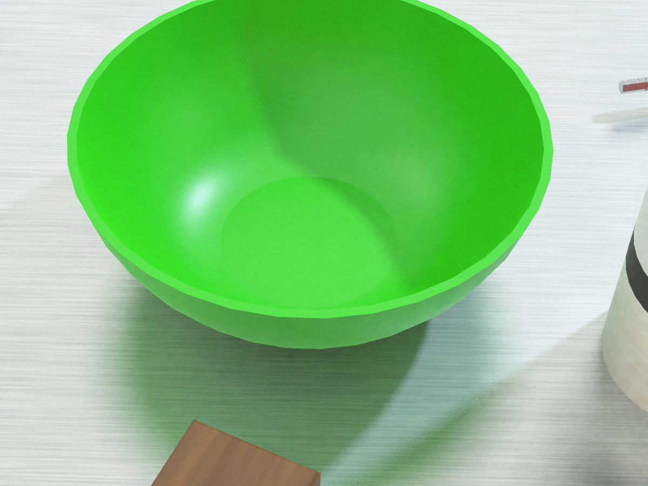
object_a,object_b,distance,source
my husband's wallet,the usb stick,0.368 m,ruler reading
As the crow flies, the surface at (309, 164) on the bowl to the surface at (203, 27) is 0.063 m.
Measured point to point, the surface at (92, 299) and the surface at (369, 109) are 0.123 m apart.
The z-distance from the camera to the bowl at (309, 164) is 0.454 m.
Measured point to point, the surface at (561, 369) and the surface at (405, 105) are 0.114 m apart.
